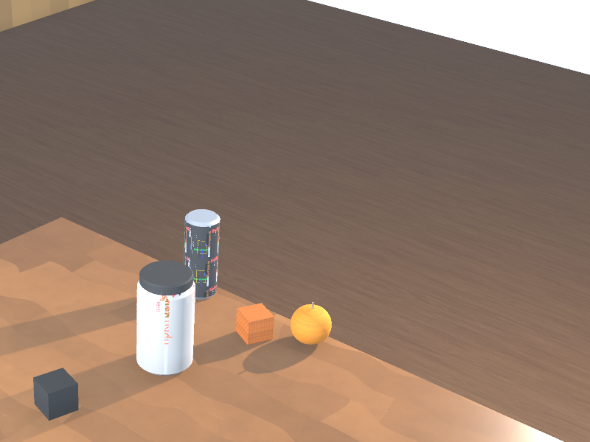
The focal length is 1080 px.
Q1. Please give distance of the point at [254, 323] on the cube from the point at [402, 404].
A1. 0.24 meters

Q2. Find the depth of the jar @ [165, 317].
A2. 1.44 meters

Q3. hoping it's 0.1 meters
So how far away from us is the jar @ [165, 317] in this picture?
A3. 1.44 meters

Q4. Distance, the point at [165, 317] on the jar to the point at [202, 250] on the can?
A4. 0.21 meters

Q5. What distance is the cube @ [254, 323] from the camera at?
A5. 1.56 meters

